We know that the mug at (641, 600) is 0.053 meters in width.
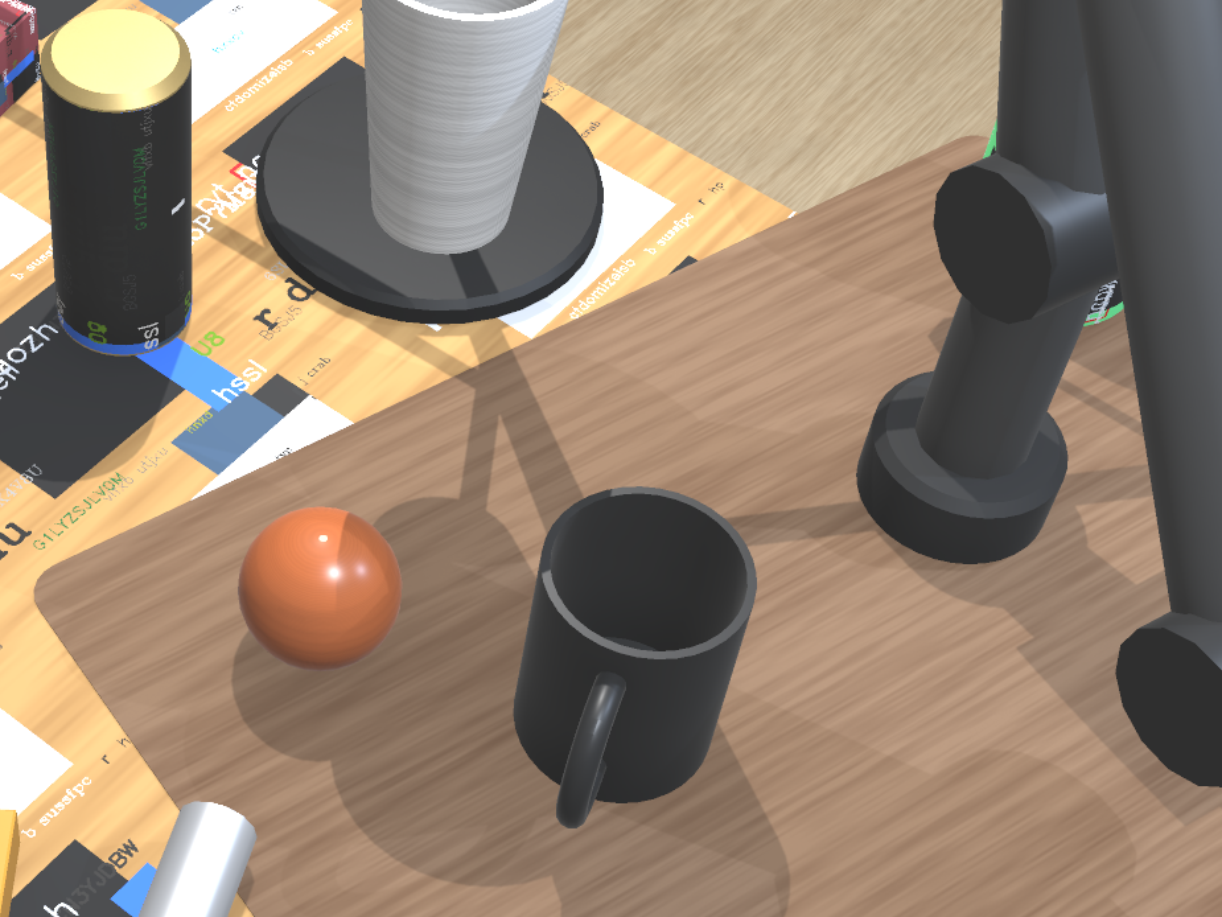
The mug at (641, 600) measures 0.053 meters across.
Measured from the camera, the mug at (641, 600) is 0.654 meters away.
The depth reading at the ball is 0.63 meters.
